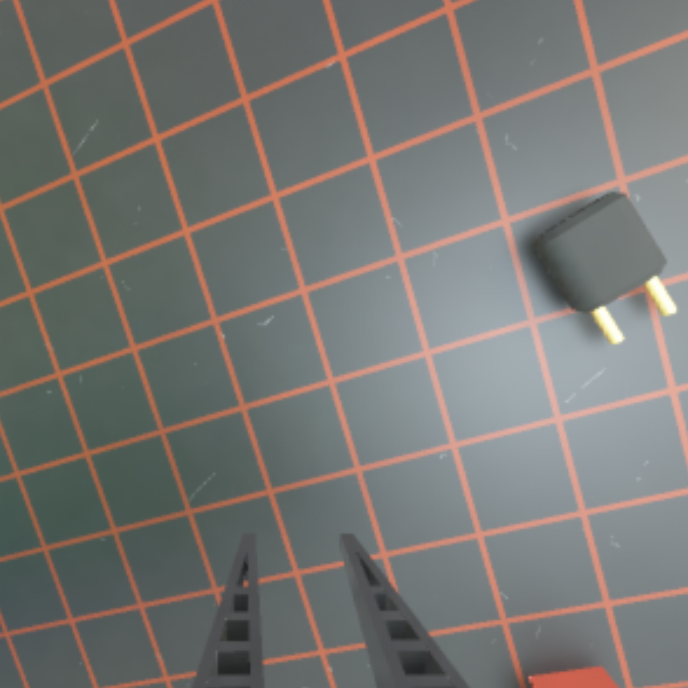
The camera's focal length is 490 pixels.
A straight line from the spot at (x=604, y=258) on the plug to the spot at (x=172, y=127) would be 6.9 inches long.
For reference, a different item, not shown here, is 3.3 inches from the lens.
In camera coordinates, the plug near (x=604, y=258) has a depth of 8 inches.
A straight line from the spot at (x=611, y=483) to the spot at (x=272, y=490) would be 5.4 inches long.
